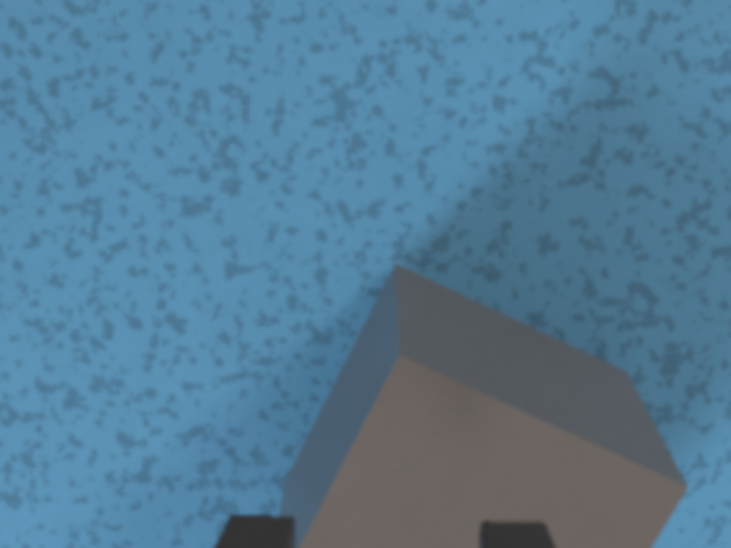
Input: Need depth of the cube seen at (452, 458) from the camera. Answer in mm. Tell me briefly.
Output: The cube seen at (452, 458) sits about 144 mm away.
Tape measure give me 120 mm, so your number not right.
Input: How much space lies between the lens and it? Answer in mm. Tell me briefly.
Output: 120 mm, going by the figure you gave.
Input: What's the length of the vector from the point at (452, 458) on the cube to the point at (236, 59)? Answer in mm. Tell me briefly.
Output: It comes to 53 mm.
